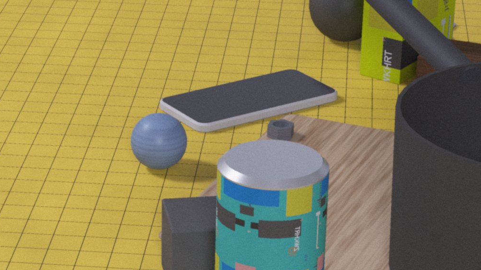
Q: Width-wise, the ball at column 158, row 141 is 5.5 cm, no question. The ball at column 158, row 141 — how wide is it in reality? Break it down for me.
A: True size = 5.5 cm, as given
No estimate is needed, so the answer is 5.5 cm.
